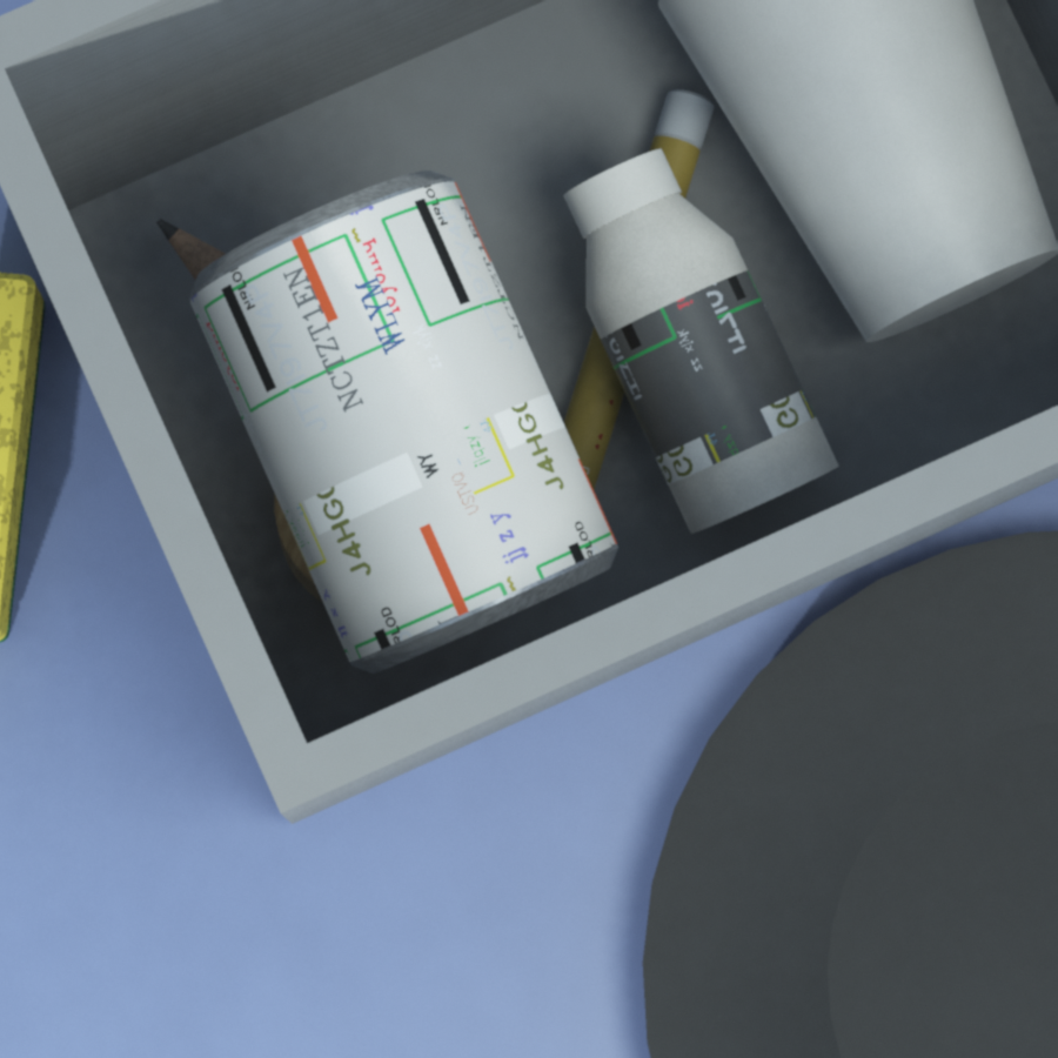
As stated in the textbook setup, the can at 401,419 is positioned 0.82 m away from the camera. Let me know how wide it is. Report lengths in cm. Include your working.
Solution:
Depth = 82.0 cm (your figure)
Endpoints: (268, 476), (532, 358)
Size in pixels = sqrt((532 - 268)^2 + (476 - 358)^2) = 289 px
Focal length: about 3210 px
True size = depth * size in pixels / focal length = 82.0 * 289 / 3210 = 7.4 cm
